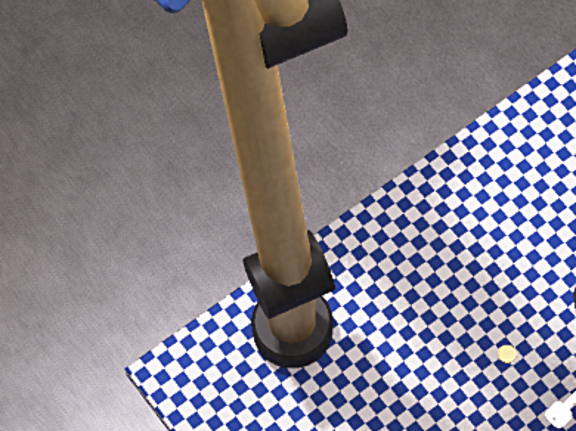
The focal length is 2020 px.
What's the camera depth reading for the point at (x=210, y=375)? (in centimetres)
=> Maybe 208 cm.
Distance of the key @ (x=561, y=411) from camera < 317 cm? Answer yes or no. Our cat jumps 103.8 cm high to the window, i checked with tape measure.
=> yes
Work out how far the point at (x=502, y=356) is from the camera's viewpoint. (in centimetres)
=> Around 208 cm.
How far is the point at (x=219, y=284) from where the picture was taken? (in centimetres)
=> Depth: 284 cm.
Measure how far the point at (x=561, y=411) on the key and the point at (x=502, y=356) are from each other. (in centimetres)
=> I'd say 8 cm.
